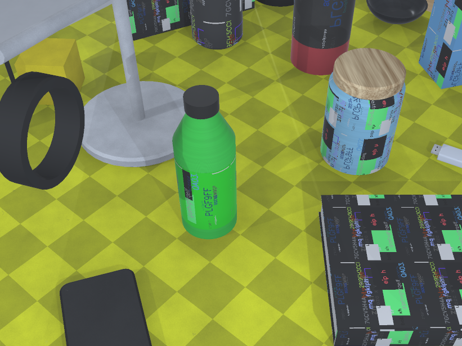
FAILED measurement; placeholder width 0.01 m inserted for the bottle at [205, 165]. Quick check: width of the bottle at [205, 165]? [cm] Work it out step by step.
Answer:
Distance from the camera: about 52.5 cm
Endpoints: (175, 162), (235, 161)
Span in the image = sqrt((235 - 175)^2 + (162 - 161)^2) = 60 px
Focal length: about 590 px
True span = distance from the camera * span in the image / focal length = 52.5 * 60 / 590 = 5.3 cm
